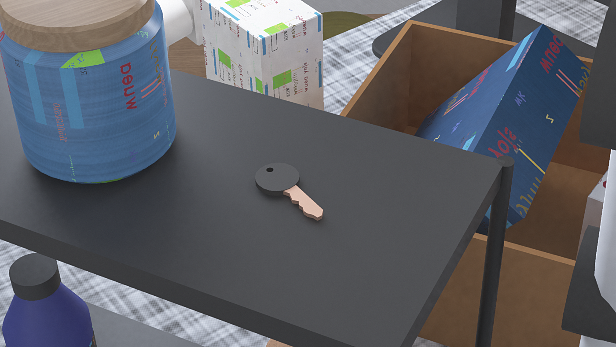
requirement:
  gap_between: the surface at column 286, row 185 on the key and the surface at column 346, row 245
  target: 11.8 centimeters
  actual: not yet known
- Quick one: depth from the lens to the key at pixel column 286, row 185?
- around 57.7 centimeters
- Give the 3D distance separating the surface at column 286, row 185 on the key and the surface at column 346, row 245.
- around 5.3 centimeters
